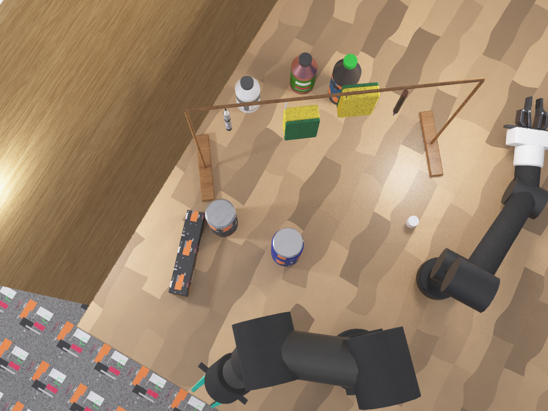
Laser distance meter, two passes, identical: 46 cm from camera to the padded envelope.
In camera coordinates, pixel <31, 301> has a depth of 237 cm.
